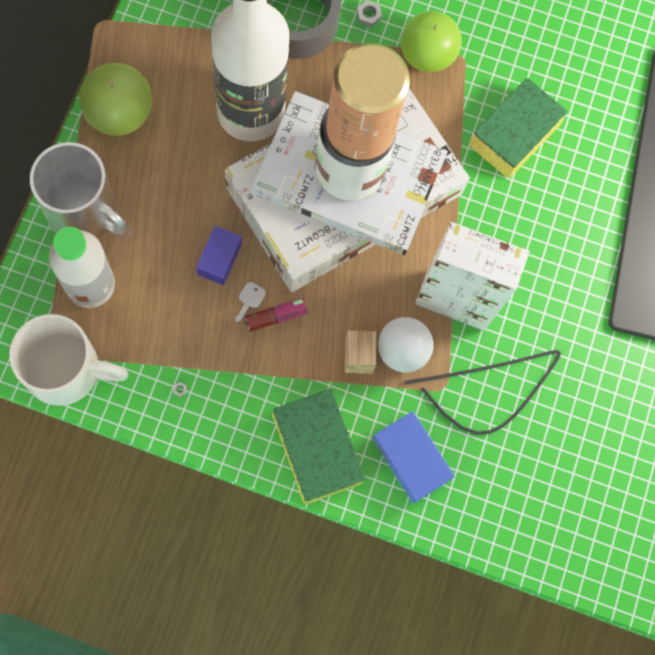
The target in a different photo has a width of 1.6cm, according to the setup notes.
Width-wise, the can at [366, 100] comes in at 6cm.
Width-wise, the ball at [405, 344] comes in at 5cm.
